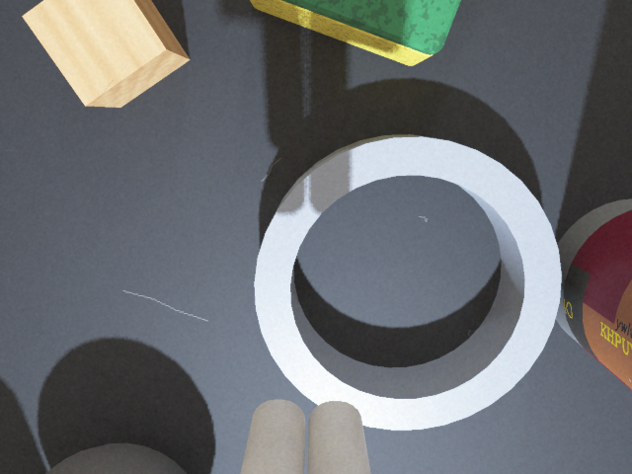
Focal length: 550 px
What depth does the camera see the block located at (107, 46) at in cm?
~15.8 centimeters

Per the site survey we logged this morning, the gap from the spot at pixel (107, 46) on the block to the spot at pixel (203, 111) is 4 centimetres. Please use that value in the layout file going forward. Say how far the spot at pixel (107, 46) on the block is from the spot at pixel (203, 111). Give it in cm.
4 centimeters

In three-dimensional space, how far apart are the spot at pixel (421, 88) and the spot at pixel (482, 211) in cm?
~4.9 centimeters

